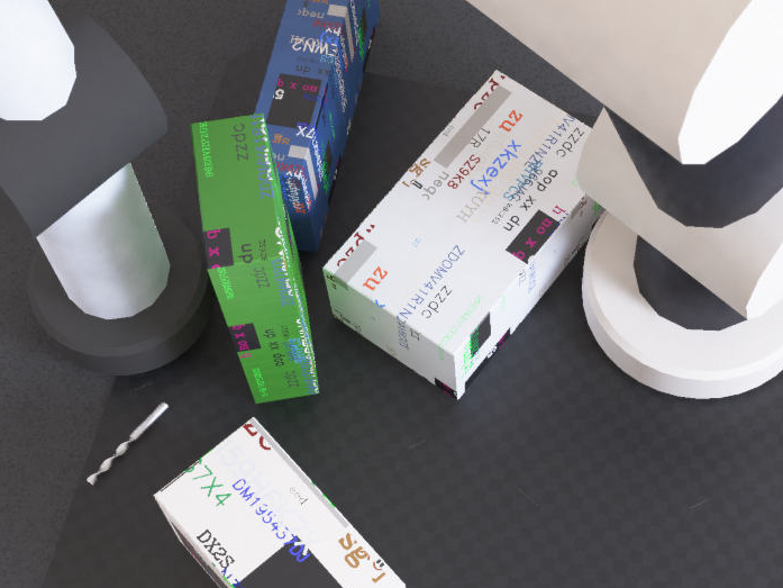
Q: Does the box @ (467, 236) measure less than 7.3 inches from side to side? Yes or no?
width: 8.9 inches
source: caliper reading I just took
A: No
